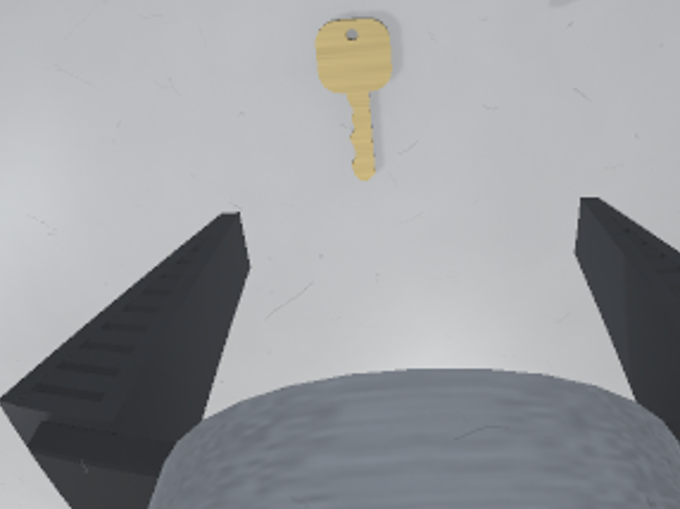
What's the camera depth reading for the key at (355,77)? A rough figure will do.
18 cm
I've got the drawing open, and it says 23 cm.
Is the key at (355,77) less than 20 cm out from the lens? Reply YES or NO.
NO
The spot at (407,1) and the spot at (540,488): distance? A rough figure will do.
21 cm
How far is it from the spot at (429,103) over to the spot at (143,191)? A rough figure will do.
15 cm
